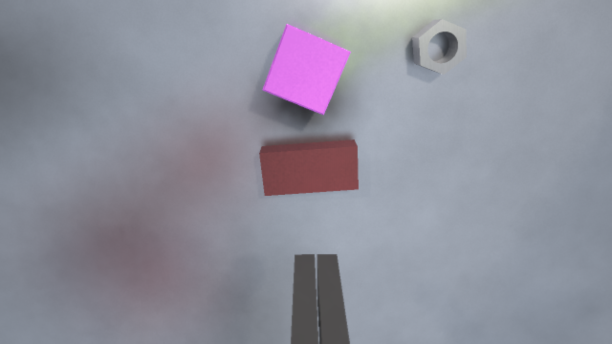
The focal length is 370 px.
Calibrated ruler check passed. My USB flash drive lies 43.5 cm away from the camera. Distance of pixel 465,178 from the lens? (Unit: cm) 24.7 cm
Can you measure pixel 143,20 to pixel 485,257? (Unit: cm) 27.5 cm
